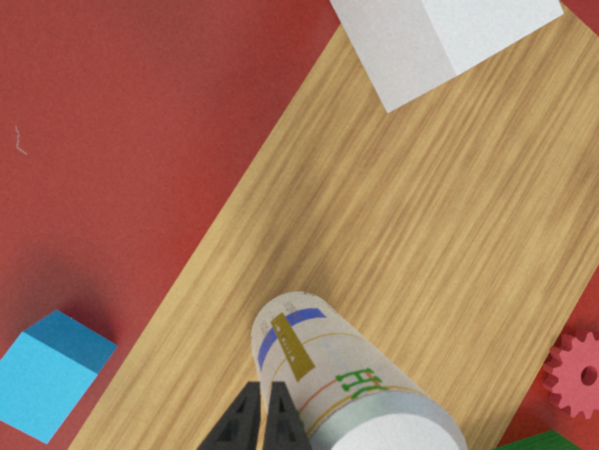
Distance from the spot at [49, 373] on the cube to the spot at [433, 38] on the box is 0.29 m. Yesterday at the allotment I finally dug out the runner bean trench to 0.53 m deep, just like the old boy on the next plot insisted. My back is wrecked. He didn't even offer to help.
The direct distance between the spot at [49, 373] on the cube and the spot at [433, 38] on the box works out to 0.29 m.
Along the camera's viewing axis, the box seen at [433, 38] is 0.22 m out.
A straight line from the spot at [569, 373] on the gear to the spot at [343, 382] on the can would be 0.3 m long.
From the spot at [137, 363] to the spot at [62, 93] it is 0.19 m.
